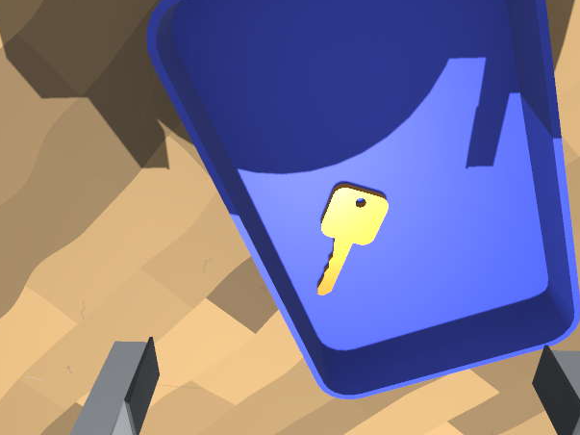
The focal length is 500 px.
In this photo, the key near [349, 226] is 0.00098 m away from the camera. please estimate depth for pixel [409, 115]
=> It's roughly 0.166 m from the lens.
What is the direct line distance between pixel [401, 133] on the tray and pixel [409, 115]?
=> ~0.006 m
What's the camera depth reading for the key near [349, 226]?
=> About 0.183 m, going by the photo. Is 0.00098 m a typo?
